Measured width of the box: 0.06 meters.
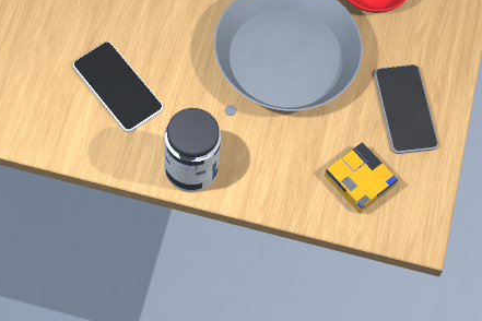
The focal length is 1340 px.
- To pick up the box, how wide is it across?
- 0.06 meters
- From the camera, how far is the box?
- 1.54 meters
